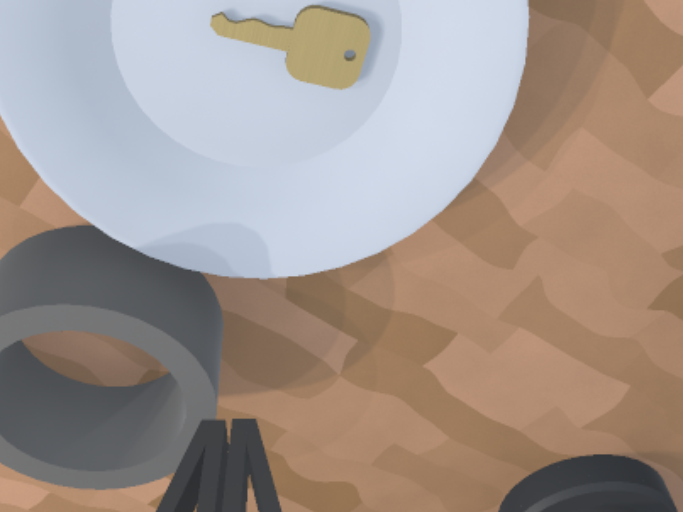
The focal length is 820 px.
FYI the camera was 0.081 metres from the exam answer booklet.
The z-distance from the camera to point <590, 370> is 0.38 metres.
